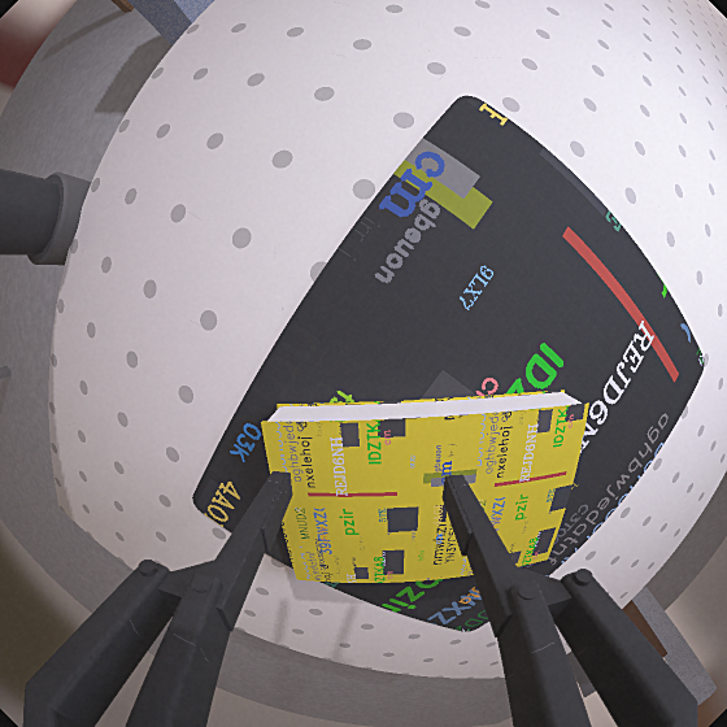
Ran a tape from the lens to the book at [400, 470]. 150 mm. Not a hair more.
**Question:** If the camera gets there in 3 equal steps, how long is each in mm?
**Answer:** 50 mm

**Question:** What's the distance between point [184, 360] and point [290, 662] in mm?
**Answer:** 2502 mm

